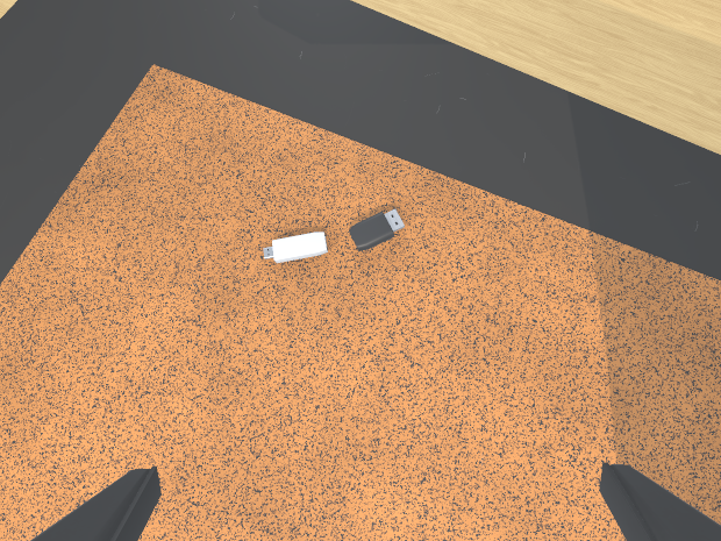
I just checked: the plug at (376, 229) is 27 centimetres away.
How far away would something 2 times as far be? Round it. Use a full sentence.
It works out to 54 centimetres.
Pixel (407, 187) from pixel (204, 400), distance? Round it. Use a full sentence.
The vector from pixel (407, 187) to pixel (204, 400) has a length of 14 centimetres.
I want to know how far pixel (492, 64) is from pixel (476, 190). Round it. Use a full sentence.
A string stretched from pixel (492, 64) to pixel (476, 190) would measure 8 centimetres.
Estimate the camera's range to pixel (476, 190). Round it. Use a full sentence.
Pixel (476, 190) is at a depth of 28 centimetres.
